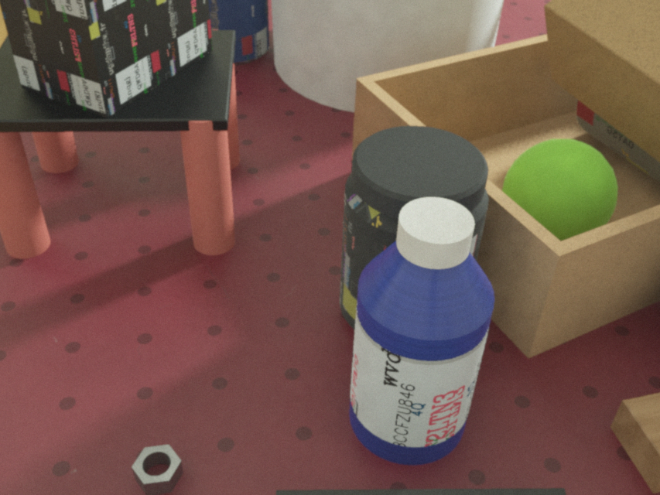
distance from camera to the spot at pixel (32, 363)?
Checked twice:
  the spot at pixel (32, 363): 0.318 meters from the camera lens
0.318 meters, as you mentioned.
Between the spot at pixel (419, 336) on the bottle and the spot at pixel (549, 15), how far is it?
It comes to 0.223 meters.
